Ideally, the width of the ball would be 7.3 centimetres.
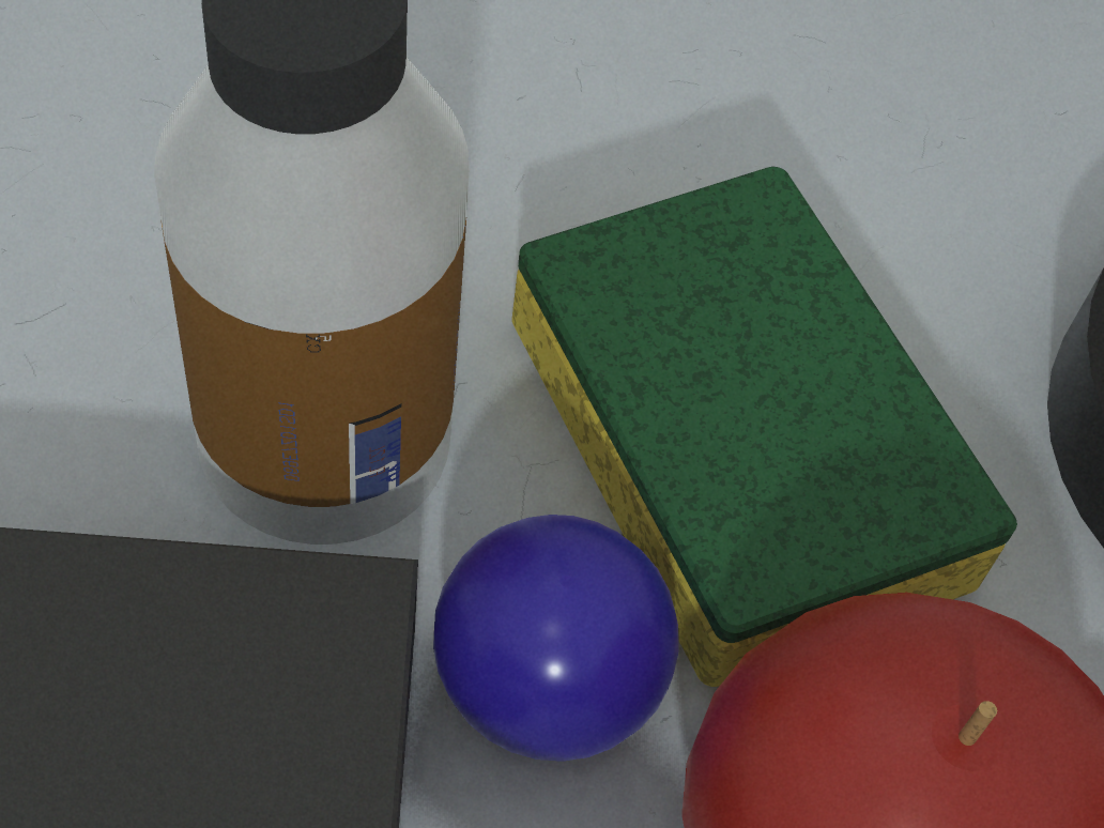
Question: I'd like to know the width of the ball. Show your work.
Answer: Depth ≈ 30.4 cm
Endpoints: (468, 550), (642, 724)
Span in pixels = sqrt((642 - 468)^2 + (724 - 550)^2) = 246 px
Focal length ≈ 1780 px
Physical span = depth * span in pixels / focal length = 30.4 * 246 / 1780 = 4.2 cm
